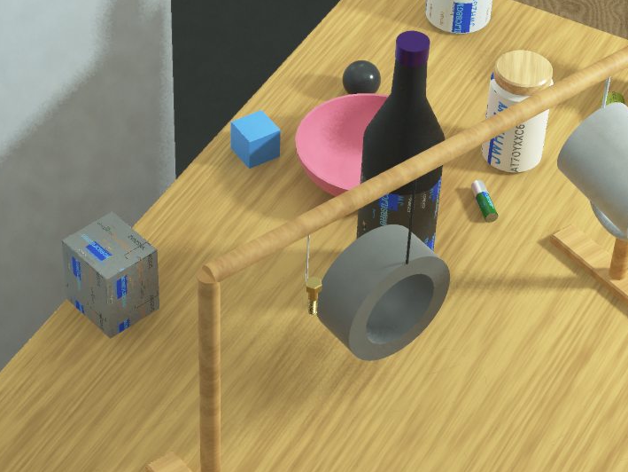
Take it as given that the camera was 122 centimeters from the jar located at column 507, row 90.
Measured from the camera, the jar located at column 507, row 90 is 122 centimeters away.
